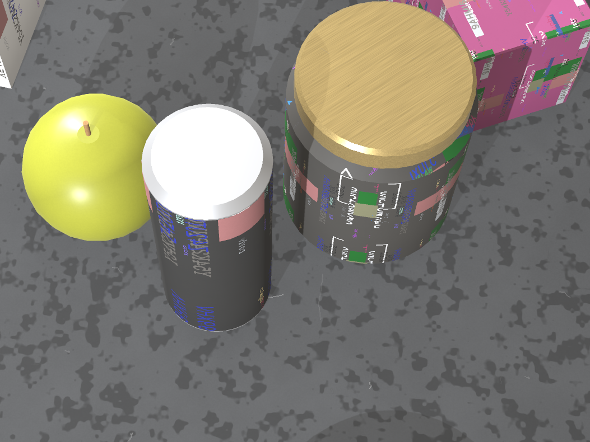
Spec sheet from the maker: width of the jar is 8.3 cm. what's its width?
8.3 cm
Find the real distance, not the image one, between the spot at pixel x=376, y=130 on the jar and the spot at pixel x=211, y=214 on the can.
8.5 cm
